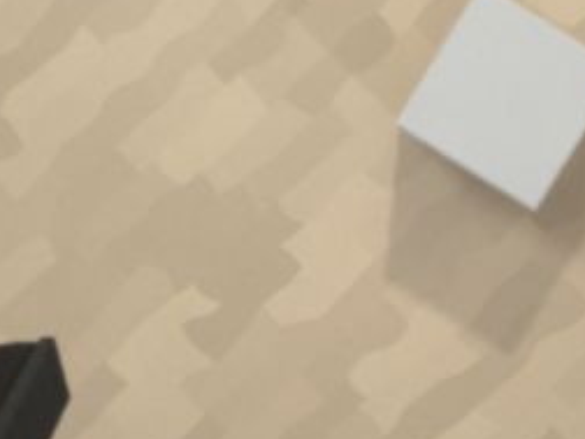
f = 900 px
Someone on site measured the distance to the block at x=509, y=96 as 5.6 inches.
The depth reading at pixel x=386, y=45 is 6.7 inches.
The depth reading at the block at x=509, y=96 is 5.6 inches.
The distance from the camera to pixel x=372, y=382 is 7.1 inches.
